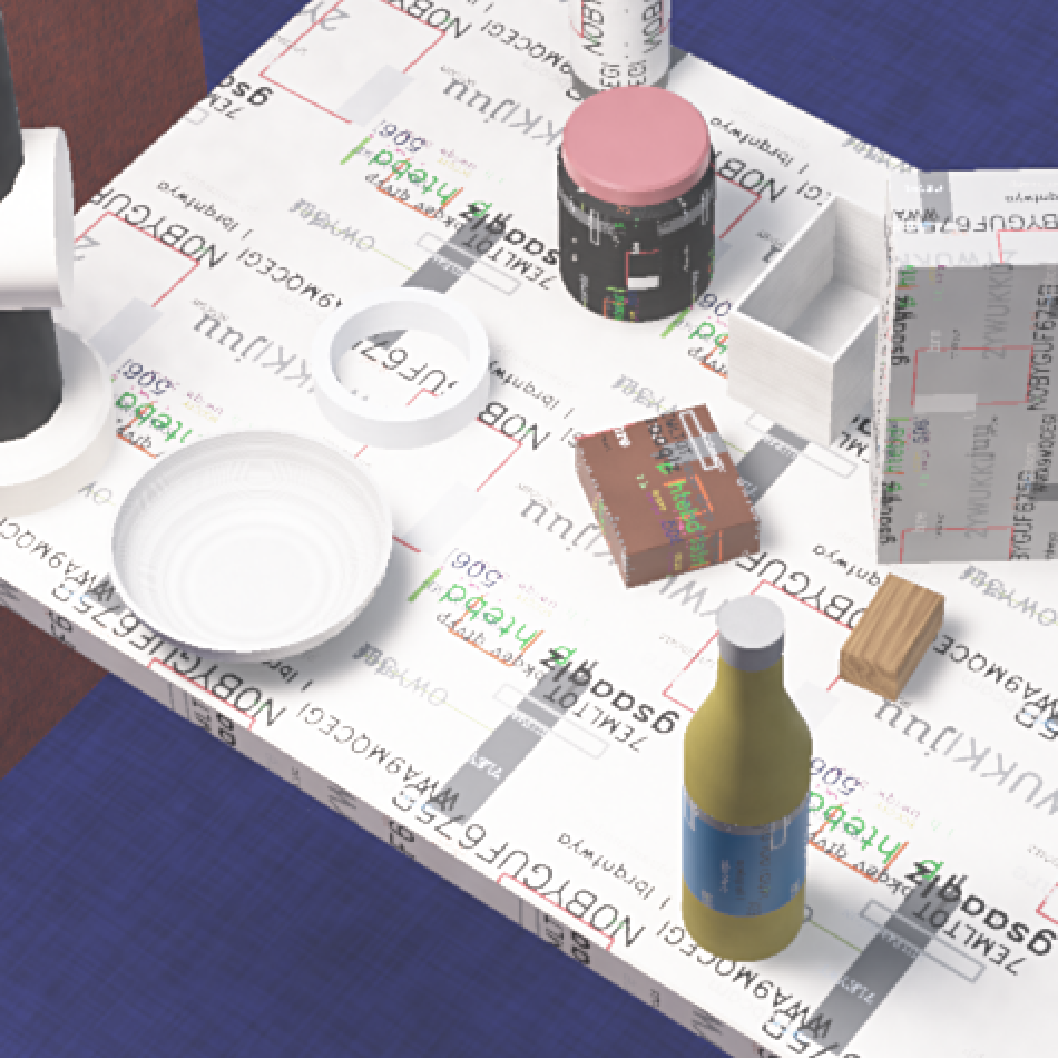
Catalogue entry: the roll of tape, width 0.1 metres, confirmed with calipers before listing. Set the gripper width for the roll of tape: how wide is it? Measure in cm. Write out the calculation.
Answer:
Physical size: about 10.0 cm (given)
There's nothing to calculate: the width is 10.0 cm.
